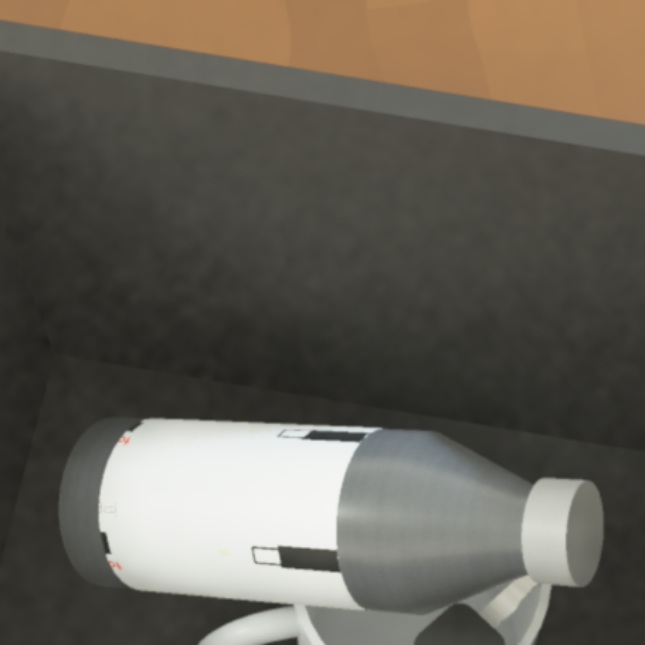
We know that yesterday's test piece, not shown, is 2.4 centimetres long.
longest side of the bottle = 16.6 centimetres
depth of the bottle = 51.3 centimetres
